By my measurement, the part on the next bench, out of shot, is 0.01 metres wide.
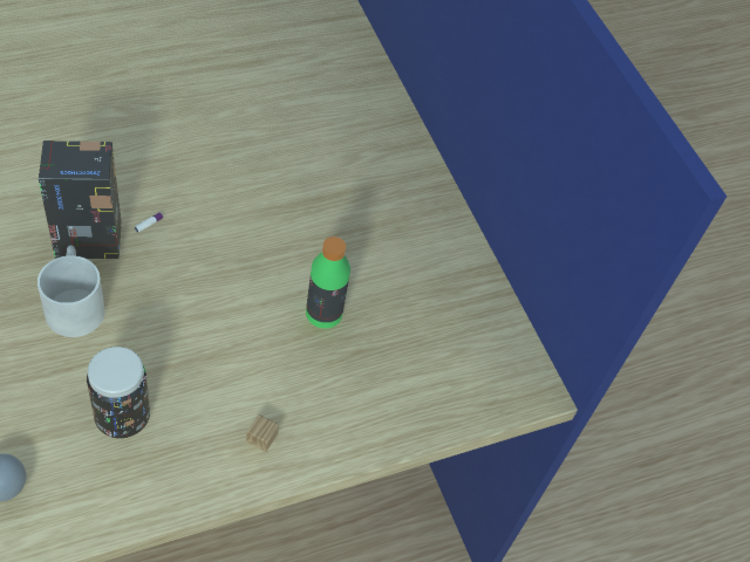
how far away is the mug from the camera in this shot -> Close to 1.42 metres.
